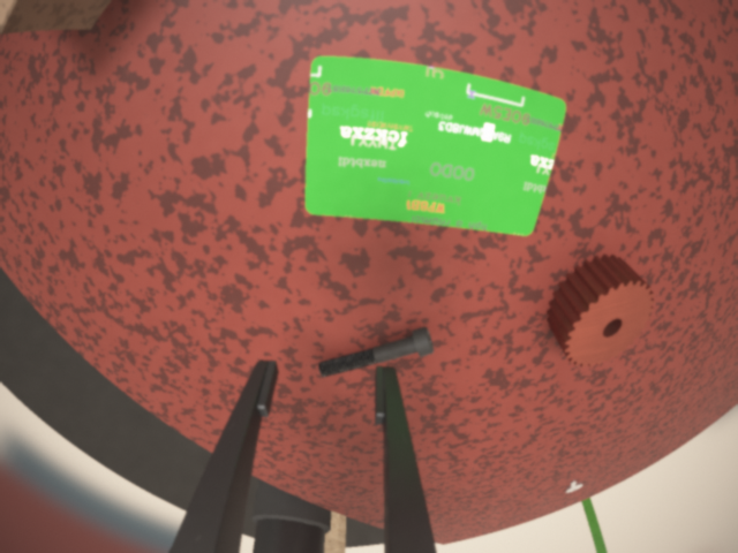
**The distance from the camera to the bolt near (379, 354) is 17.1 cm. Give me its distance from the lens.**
17.1 cm

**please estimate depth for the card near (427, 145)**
12.2 cm

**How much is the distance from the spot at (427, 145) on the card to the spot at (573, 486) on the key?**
52.1 cm

